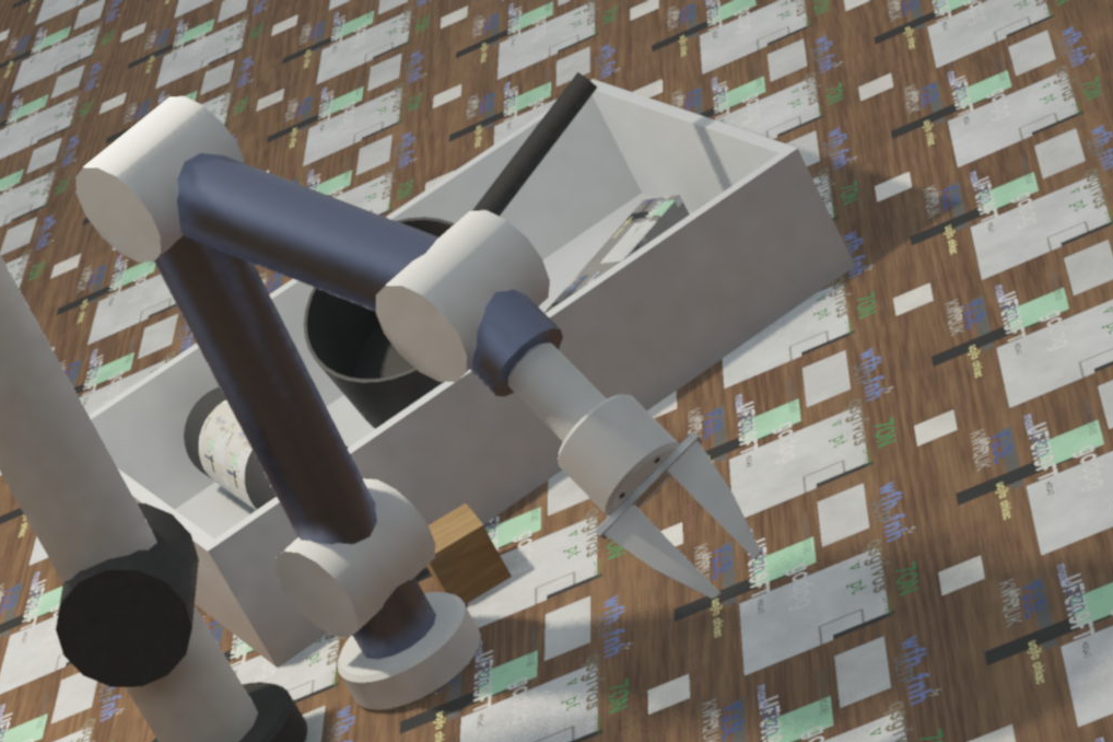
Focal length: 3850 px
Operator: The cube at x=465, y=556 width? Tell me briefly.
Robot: I'd put it at 5 centimeters.
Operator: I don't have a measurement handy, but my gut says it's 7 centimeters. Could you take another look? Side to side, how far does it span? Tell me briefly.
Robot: It measures about 5 centimeters.
